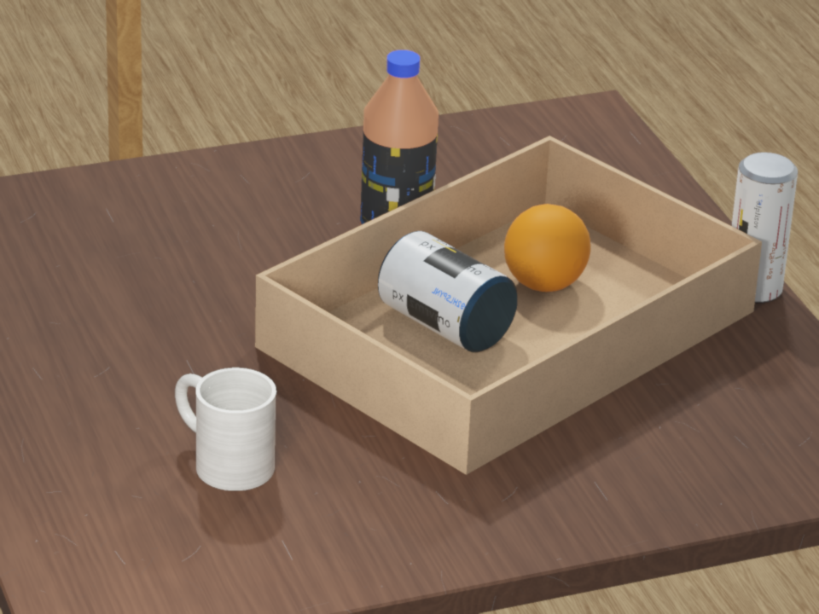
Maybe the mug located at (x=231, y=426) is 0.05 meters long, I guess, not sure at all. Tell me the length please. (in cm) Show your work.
Distance from the camera ≈ 234.0 cm
Edge pixels: (225, 368), (225, 489)
Size in the image = 489 - 368 = 121 px
Focal length ≈ 2840 px
True size = distance from the camera * size in the image / focal length = 234.0 * 121 / 2840 = 10.0 cm
